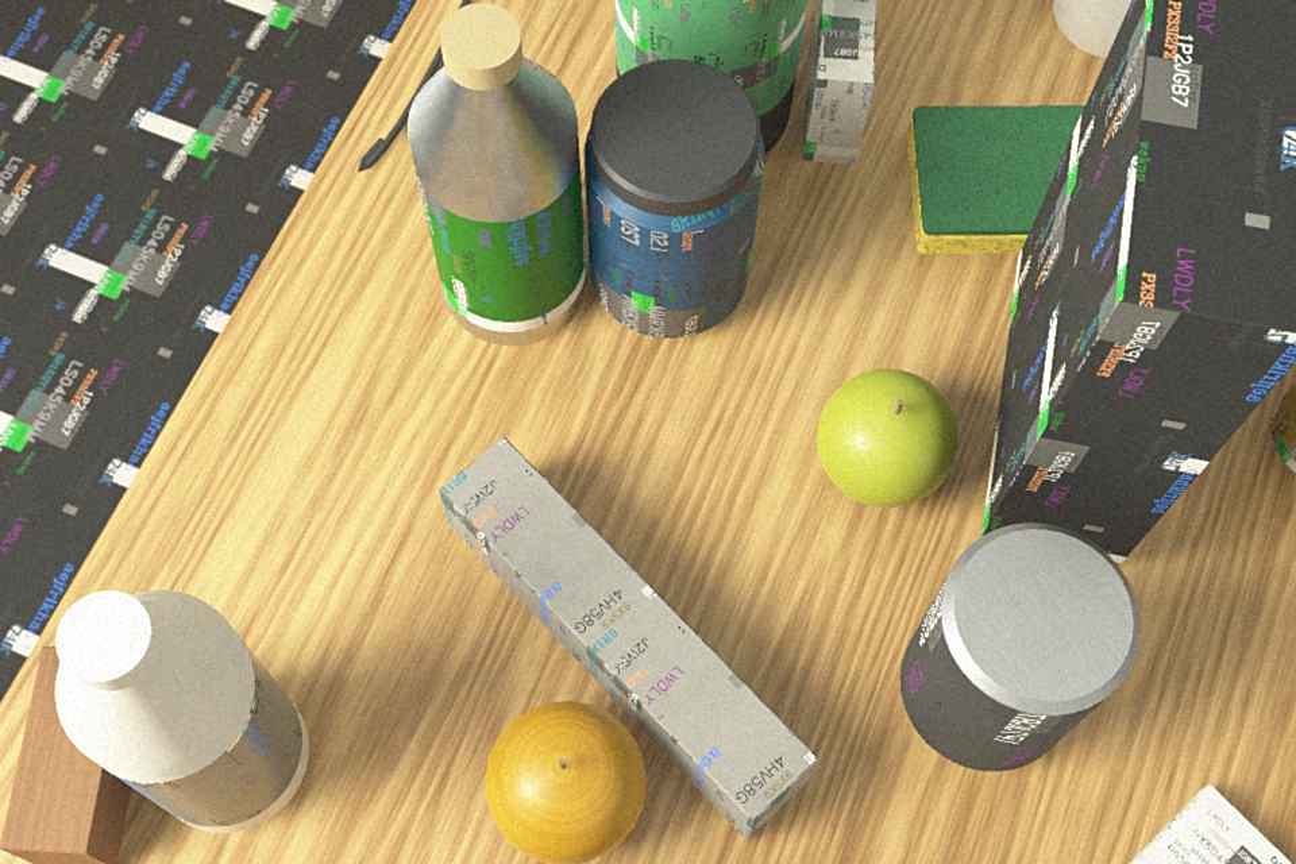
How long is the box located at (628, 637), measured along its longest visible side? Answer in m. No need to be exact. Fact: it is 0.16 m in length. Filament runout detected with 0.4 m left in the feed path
0.16 m.

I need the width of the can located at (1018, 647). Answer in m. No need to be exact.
0.06 m

